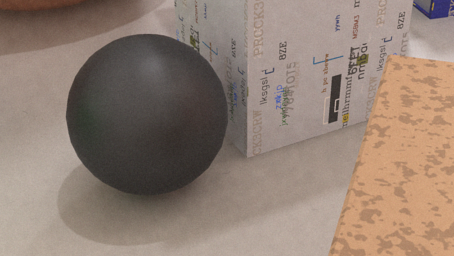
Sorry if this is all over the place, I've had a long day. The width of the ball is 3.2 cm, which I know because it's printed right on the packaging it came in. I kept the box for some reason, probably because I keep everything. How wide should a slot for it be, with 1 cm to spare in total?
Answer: 4.2 cm
